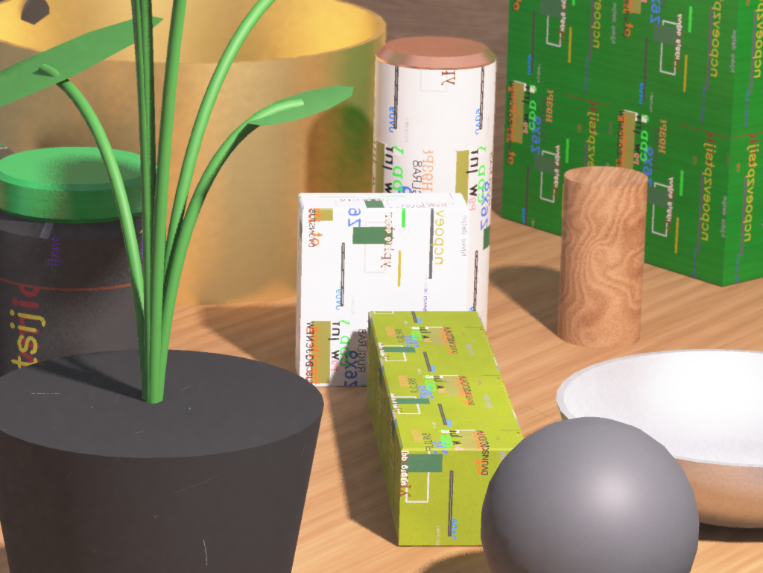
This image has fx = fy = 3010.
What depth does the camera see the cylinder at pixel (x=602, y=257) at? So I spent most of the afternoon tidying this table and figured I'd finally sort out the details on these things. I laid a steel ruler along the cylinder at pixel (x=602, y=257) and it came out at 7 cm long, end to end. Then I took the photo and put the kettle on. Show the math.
Actual size ≈ 7.0 cm (from the question)
Opposite edges: (597, 348), (606, 166)
Apparent size = sqrt((606 - 597)^2 + (348 - 166)^2) = 182 px
Depth = focal length * actual size / apparent size = 3010 * 7.0 / 182 = 115.8 cm
